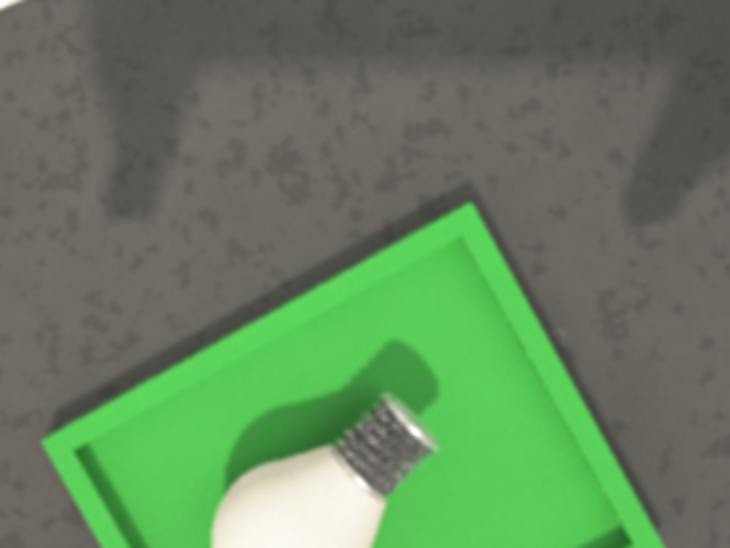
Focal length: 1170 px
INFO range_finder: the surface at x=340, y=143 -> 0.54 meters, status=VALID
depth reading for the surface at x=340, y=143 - 0.54 meters
